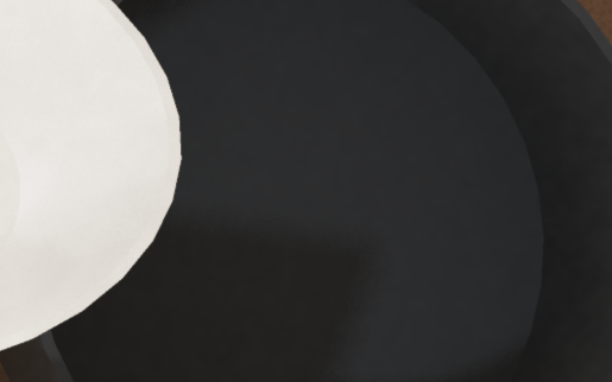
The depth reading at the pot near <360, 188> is 106 centimetres.
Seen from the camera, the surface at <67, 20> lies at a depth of 95 centimetres.
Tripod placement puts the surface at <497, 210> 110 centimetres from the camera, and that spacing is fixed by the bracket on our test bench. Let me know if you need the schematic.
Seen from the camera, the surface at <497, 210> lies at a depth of 110 centimetres.
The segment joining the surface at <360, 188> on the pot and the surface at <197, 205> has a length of 5 centimetres.
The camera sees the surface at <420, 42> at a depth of 110 centimetres.
